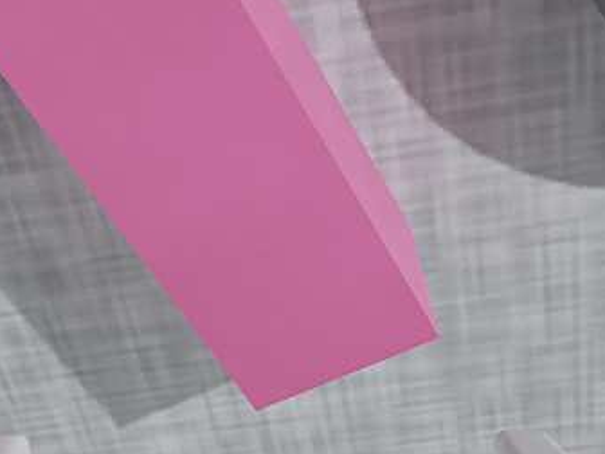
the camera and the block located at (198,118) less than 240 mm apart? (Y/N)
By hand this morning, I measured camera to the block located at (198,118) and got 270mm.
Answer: N
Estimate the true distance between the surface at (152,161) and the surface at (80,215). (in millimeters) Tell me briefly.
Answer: I get 102 mm.
